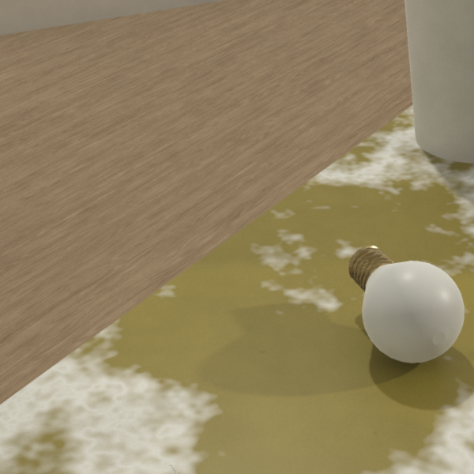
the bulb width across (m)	0.04
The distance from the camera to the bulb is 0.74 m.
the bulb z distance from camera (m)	0.74
